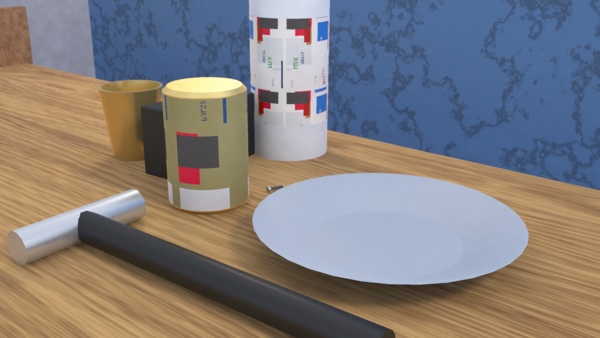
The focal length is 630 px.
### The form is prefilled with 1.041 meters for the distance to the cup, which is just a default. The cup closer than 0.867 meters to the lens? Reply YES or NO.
YES

